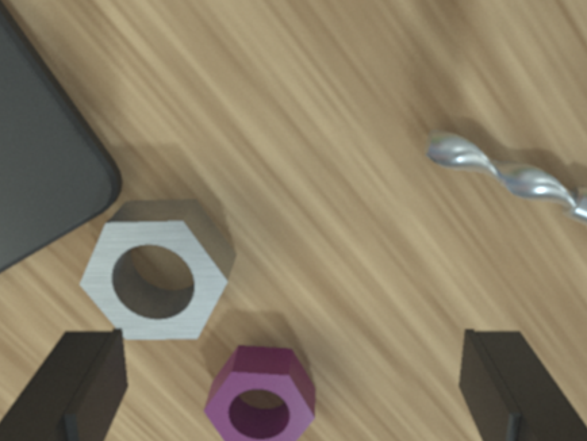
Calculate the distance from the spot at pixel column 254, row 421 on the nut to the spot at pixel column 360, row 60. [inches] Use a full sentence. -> The direct distance between the spot at pixel column 254, row 421 on the nut and the spot at pixel column 360, row 60 works out to 4.9 inches.
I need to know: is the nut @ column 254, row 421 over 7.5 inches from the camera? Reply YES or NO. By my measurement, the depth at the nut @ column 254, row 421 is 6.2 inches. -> NO
